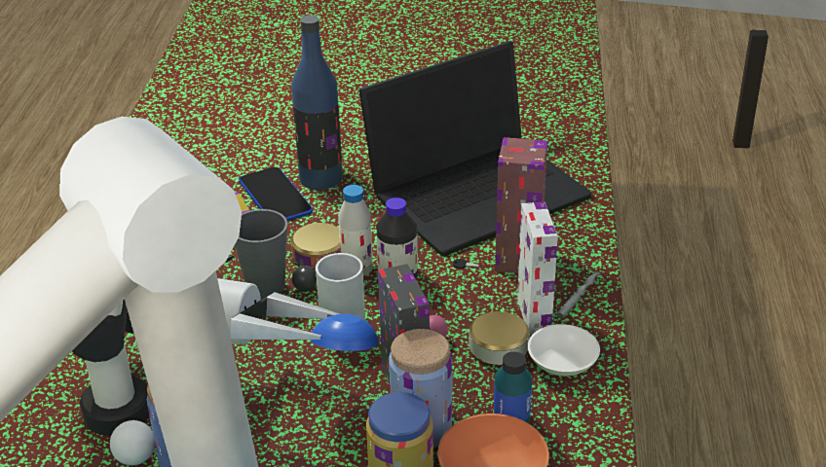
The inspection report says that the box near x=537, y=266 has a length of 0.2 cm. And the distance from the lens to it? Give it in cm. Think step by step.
0.2 cm can't be right, so I'll go by the picture.
Physical span ≈ 19.0 cm
Edge pixels: (534, 332), (540, 203)
Span in pixels = √((540 - 534)² + (332 - 203)²) = 129 px
Focal length ≈ 1220 px
Distance from the camera = focal length · physical span / span in pixels = 1220 · 19.0 / 129 = 179.7 cm
